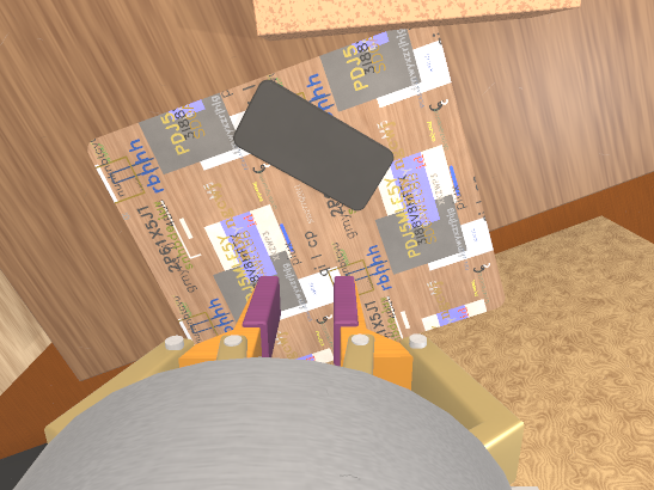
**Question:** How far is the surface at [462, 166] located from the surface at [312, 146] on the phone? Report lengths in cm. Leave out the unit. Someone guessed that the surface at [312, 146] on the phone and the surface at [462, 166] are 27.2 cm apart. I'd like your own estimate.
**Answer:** 15

